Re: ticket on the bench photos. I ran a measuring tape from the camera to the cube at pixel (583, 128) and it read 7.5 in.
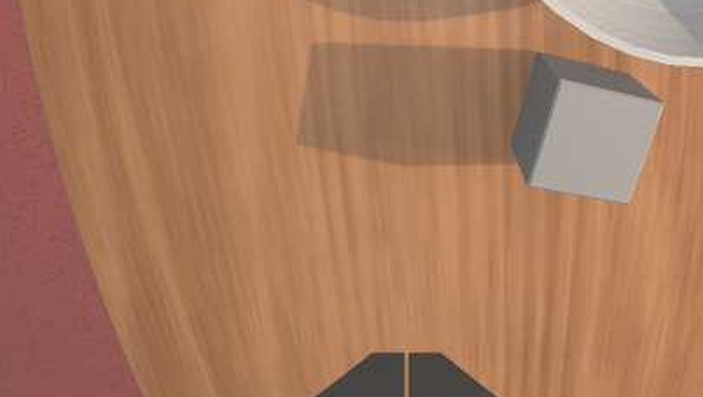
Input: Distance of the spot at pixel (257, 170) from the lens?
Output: 9.9 in
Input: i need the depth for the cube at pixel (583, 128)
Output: 7.5 in
